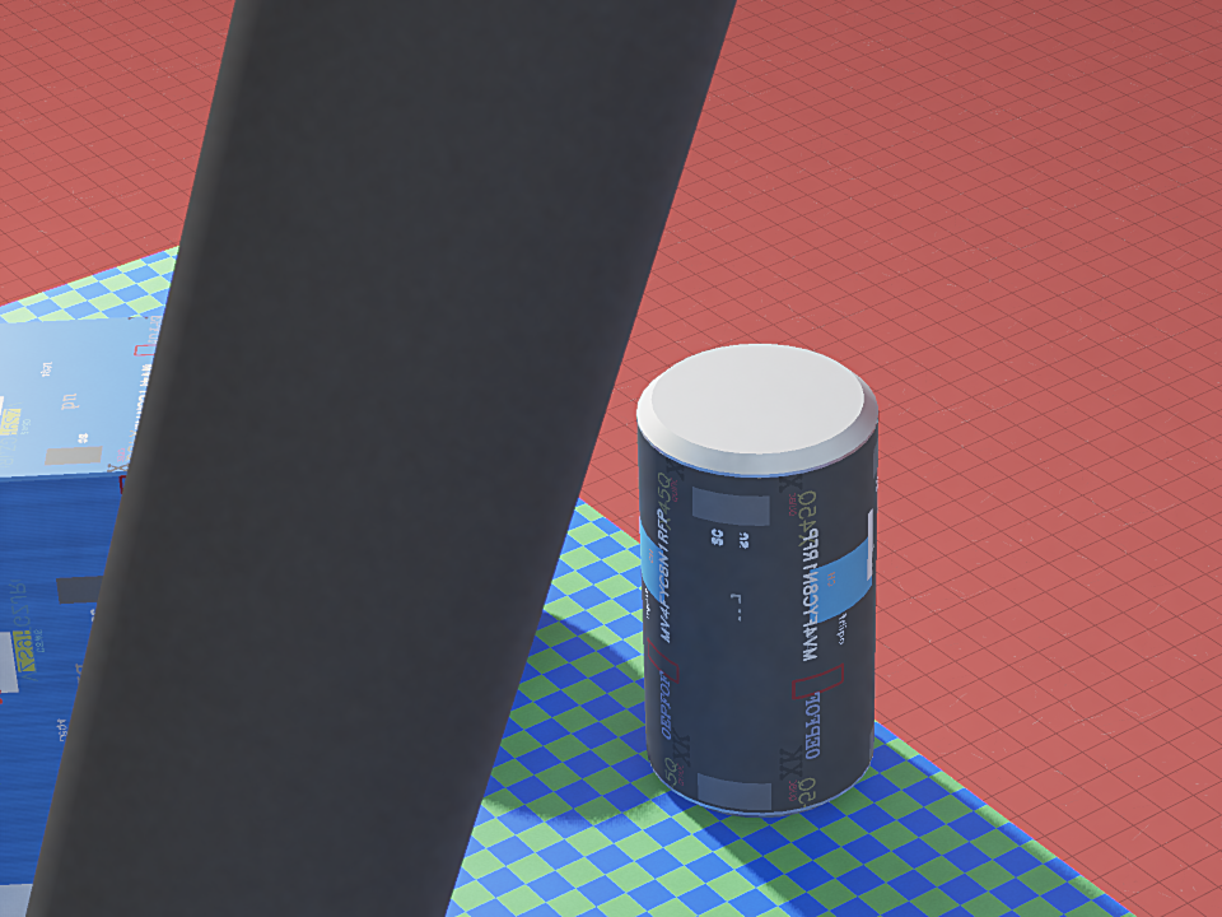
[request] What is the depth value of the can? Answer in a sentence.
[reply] That's 96 centimeters.
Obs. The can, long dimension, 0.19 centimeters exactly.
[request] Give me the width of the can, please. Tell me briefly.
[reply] Close to 6.5 centimeters.
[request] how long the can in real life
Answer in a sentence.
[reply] Roughly 13.3 centimeters. The 0.19 centimeters figure must have the wrong number or unit.
